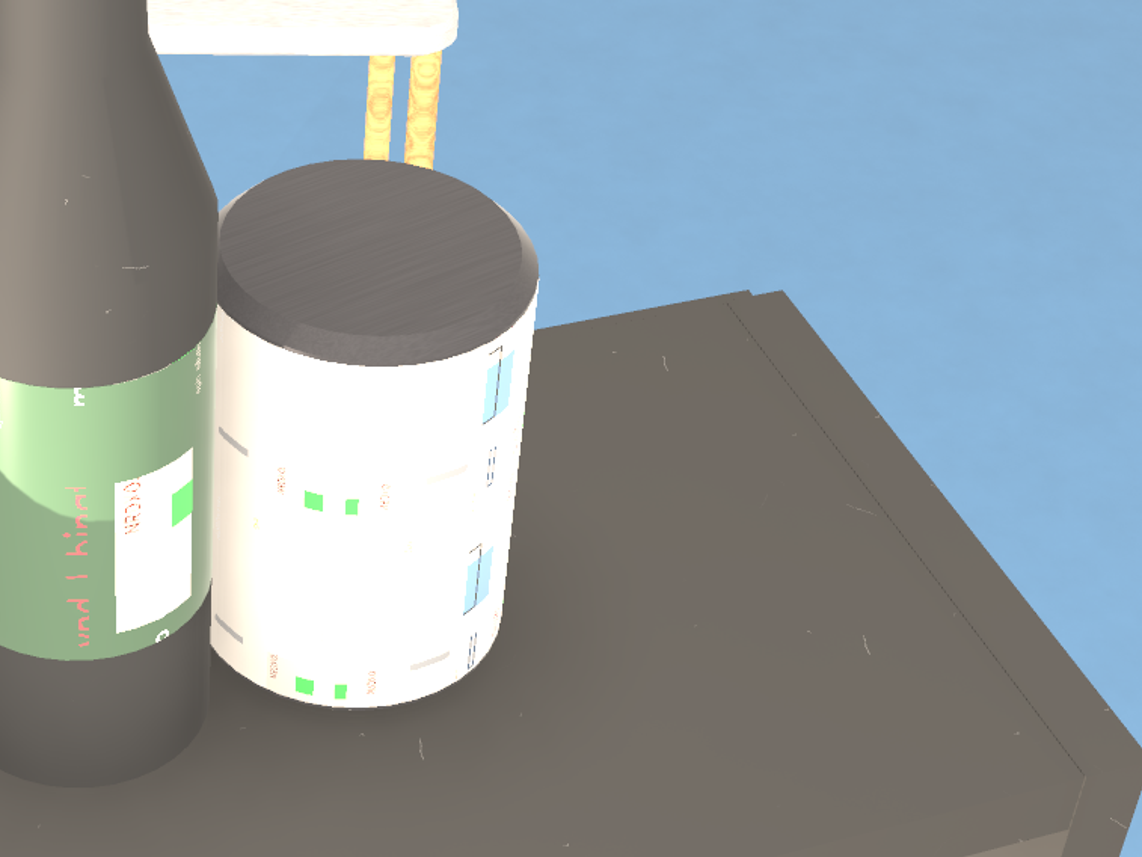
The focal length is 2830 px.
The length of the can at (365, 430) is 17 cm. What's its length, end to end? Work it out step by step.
Actual size ≈ 17.0 cm (given)
So the length is 17.0 cm.
